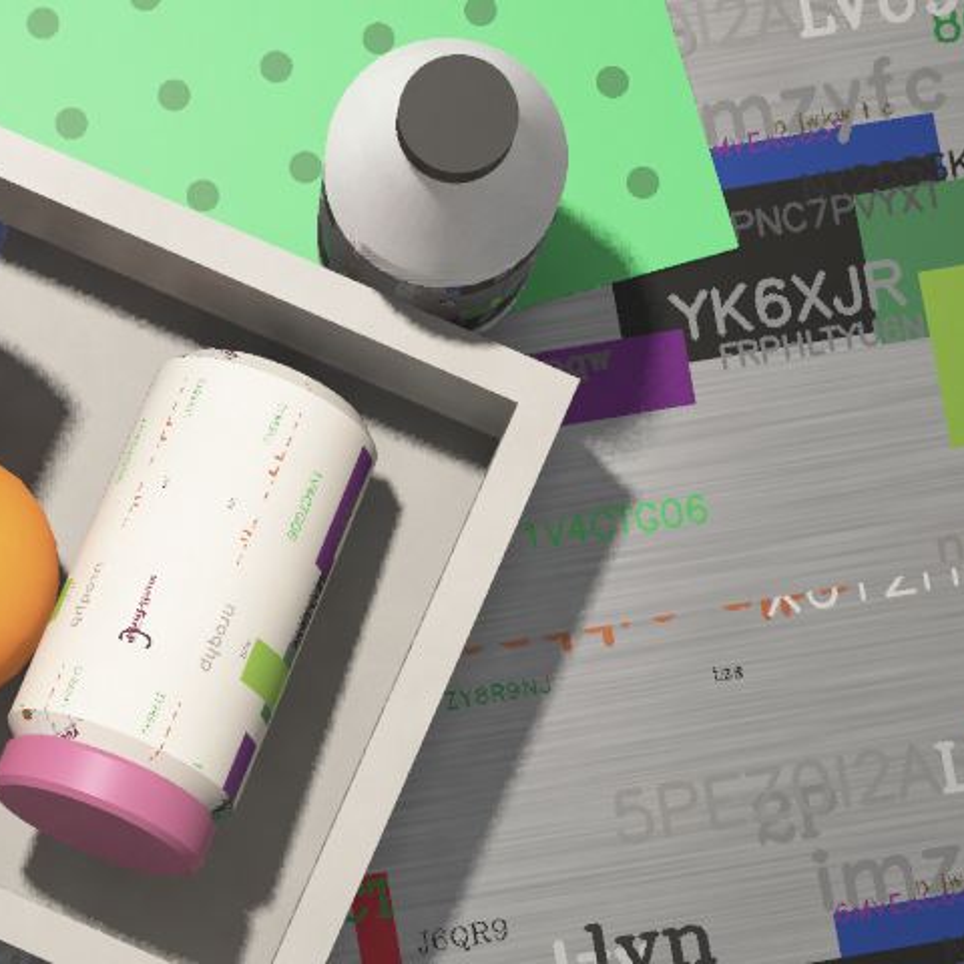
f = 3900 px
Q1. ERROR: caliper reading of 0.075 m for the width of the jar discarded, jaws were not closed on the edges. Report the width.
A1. 0.065 m

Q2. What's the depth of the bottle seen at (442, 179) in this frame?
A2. 0.974 m

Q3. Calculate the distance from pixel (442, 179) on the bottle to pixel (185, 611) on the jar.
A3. 0.142 m

